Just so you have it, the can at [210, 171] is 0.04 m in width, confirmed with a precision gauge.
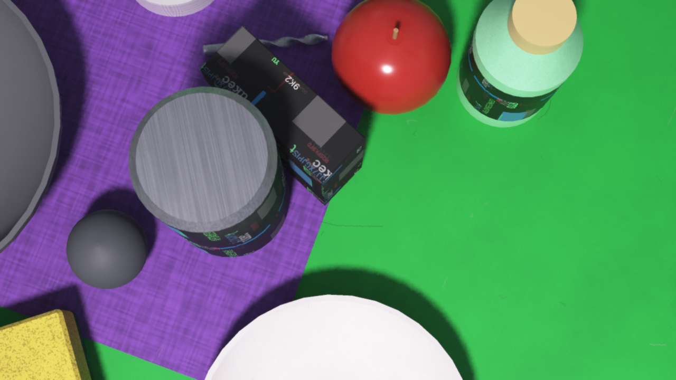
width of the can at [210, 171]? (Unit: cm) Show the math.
Actual size = 4.0 cm, as given
There's nothing to calculate: the width is 4.0 cm.
